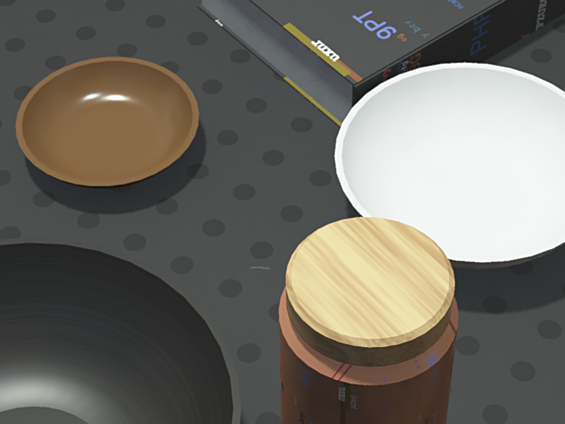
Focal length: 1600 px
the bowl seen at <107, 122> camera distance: 78.1 cm
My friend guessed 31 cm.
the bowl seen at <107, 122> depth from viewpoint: 78.1 cm
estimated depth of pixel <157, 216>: 74.5 cm
